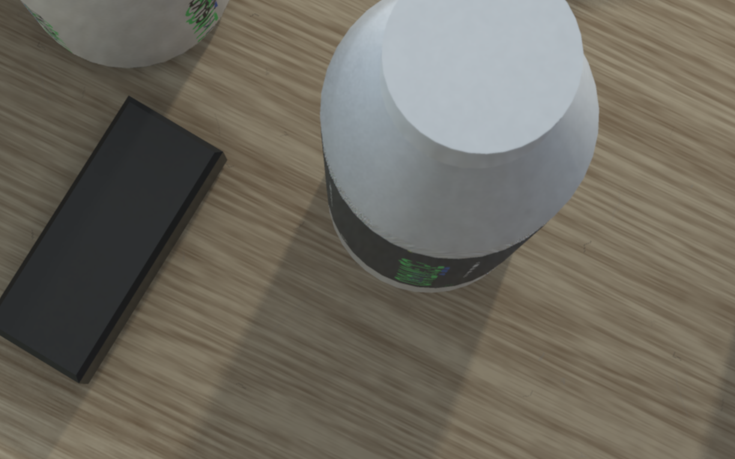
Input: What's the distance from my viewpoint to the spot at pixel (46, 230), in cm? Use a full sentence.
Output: Relative to the camera, the spot at pixel (46, 230) sits at a depth of 32 cm.
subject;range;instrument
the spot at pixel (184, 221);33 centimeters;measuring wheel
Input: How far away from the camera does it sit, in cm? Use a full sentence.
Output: The depth of the spot at pixel (184, 221) is 33 cm.
